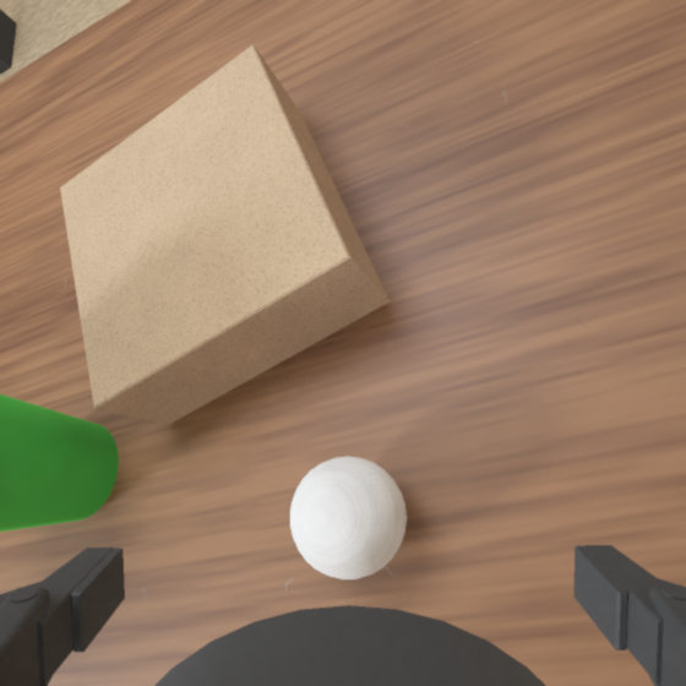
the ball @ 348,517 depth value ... 17 cm.
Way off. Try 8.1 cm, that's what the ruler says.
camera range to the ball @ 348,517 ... 8.1 cm.
